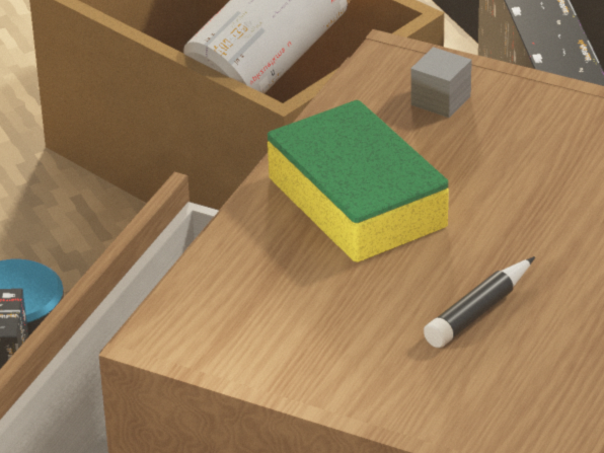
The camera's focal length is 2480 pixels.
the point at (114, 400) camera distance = 5 feet
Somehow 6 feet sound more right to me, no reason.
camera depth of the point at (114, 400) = 5 feet
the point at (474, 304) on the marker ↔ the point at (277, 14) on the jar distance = 2 feet
